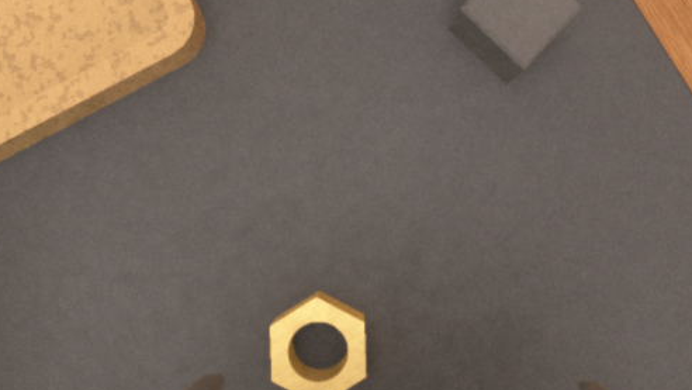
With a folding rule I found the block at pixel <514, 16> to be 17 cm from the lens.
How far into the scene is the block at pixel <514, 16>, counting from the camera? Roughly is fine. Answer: 17 cm
